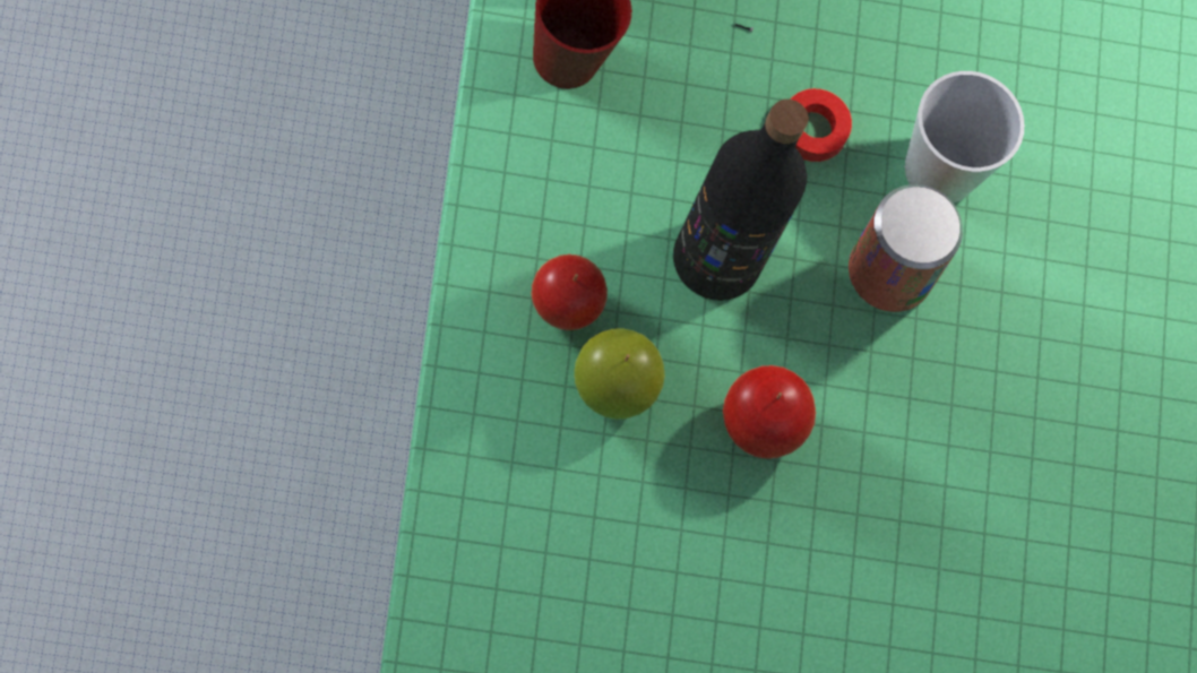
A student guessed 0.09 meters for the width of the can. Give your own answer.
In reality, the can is 0.07 meters wide.
